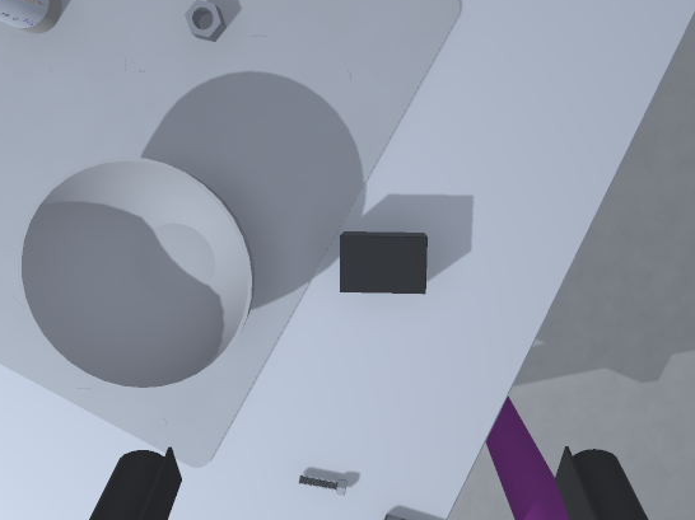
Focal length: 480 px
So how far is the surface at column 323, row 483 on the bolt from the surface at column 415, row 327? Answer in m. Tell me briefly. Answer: I'd say 0.17 m.
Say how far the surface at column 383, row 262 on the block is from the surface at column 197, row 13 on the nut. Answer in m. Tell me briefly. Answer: That's roughly 0.25 m.
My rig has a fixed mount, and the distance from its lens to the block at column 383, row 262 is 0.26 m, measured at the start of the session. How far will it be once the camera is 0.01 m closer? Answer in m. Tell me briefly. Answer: That comes to 0.25 m.
